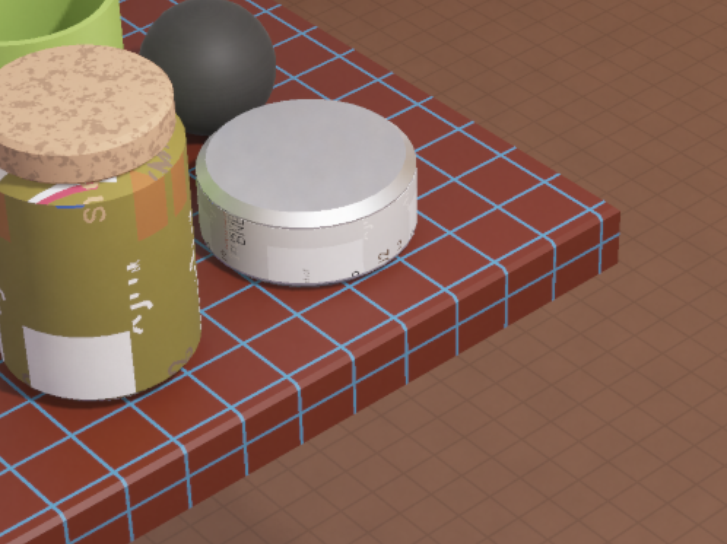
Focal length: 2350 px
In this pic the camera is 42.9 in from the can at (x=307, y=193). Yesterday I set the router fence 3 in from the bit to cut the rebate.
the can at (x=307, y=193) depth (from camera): 42.9 in.
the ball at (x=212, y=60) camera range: 45.6 in.
